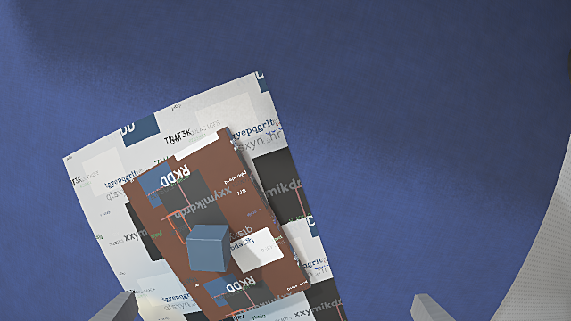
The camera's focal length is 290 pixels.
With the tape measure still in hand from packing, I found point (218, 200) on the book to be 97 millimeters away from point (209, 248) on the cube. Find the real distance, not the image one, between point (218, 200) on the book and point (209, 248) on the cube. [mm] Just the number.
97

